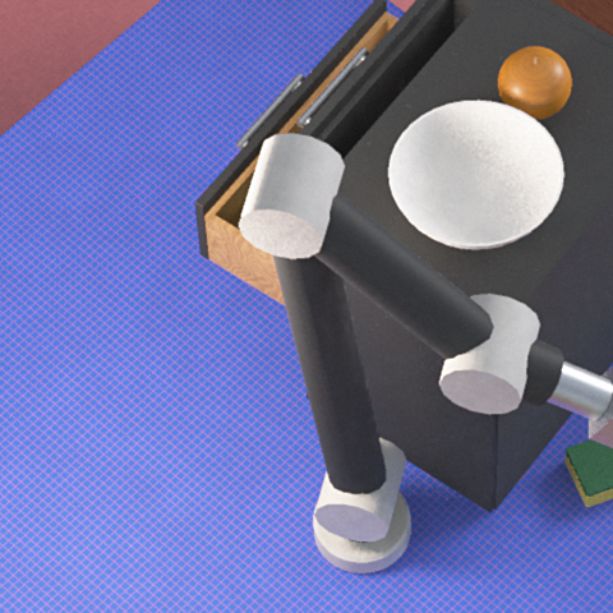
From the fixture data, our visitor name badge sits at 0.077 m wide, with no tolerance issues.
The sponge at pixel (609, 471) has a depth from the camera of 4.1 m.
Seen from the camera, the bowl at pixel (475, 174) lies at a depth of 3.9 m.
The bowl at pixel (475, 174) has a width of 0.2 m.
